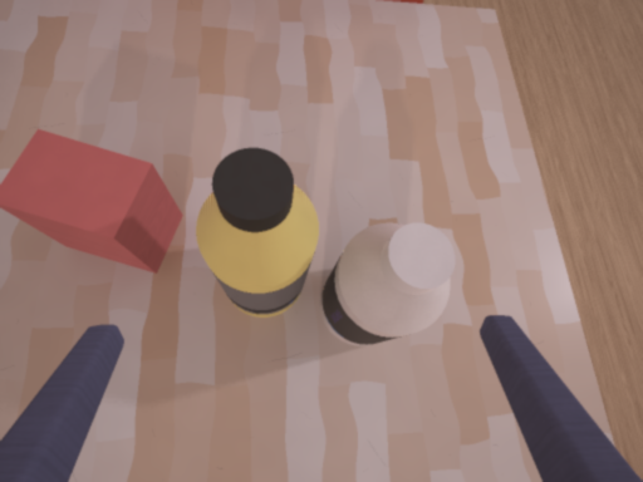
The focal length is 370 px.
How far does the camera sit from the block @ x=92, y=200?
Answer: 20.2 cm.
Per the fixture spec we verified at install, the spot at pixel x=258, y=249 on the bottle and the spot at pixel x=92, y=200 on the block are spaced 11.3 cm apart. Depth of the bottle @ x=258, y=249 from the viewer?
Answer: 15.4 cm.
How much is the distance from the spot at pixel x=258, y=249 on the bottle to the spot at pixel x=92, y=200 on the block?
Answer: 11.3 cm.
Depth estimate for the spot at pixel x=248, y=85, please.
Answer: 33.3 cm.
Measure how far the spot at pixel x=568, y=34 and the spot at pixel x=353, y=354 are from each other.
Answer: 197.1 cm.
